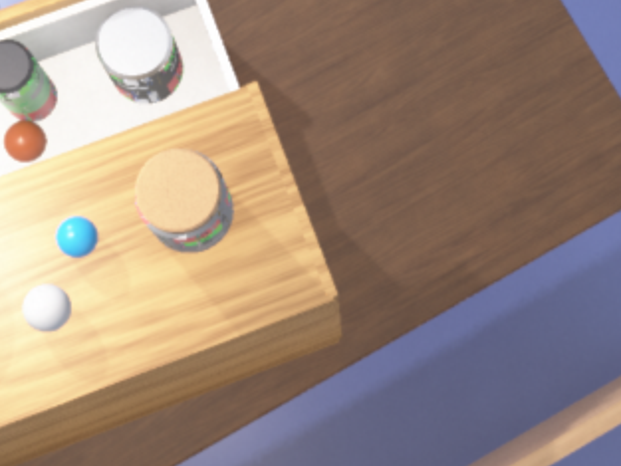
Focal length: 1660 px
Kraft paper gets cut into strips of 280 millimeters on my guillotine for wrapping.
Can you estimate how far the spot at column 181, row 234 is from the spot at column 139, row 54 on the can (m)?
0.24 m
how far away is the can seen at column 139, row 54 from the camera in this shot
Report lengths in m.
1.59 m
